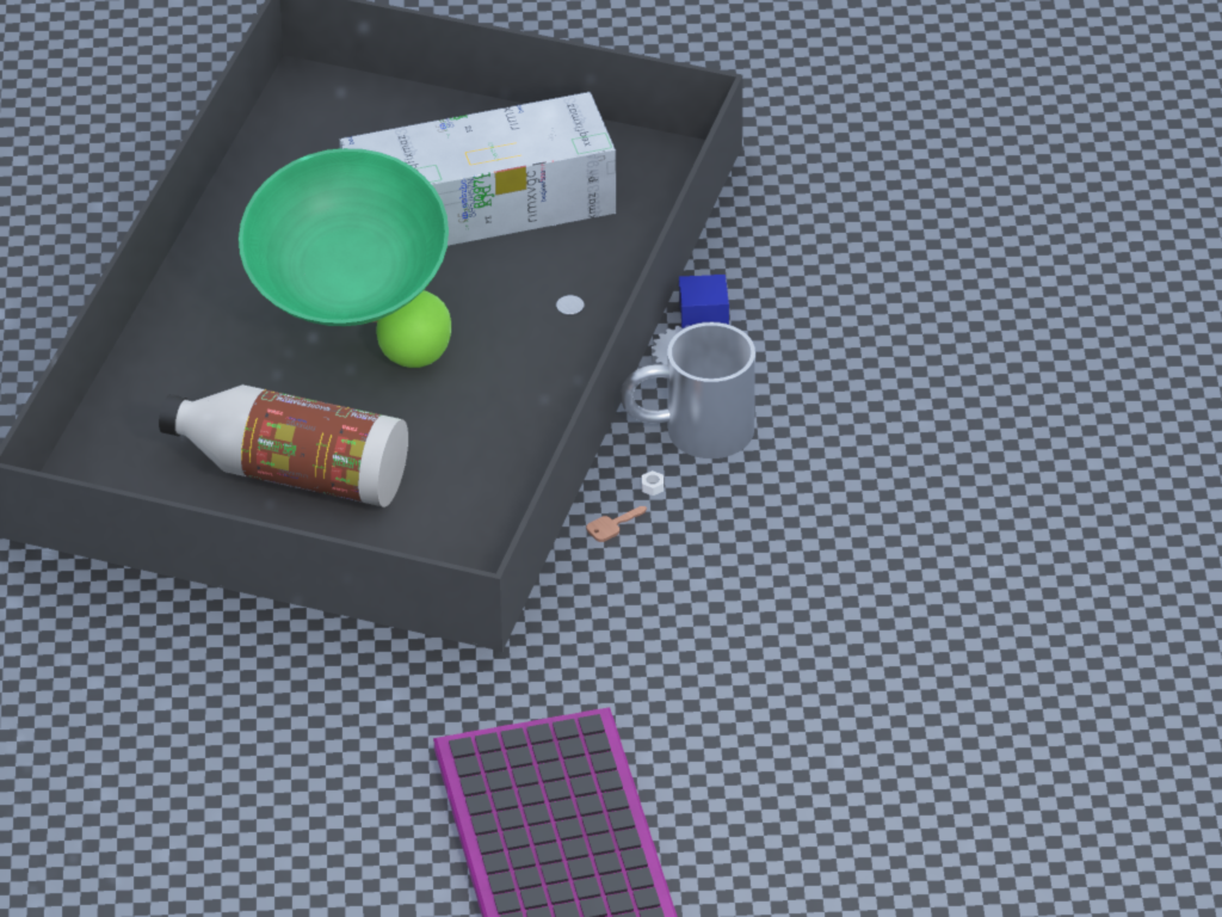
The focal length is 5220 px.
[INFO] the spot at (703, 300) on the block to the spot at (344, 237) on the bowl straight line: 0.28m
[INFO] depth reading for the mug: 3.92m
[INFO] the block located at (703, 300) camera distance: 4.06m
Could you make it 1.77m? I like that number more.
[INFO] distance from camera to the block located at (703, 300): 4.06m
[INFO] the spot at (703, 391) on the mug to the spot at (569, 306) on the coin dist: 0.21m
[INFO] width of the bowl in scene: 0.16m
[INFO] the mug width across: 0.1m
